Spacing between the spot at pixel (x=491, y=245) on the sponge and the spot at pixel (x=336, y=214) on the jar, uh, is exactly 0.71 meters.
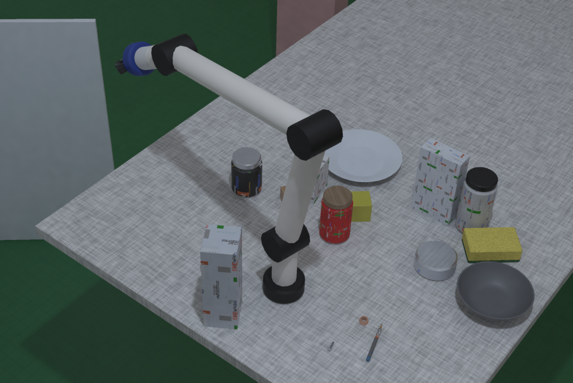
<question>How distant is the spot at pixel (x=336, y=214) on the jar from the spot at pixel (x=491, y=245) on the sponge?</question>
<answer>0.71 meters</answer>
